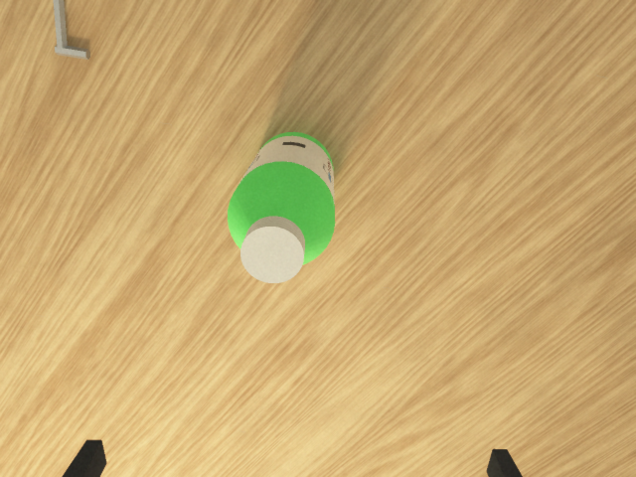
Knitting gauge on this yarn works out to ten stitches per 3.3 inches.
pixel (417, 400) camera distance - 17 inches.
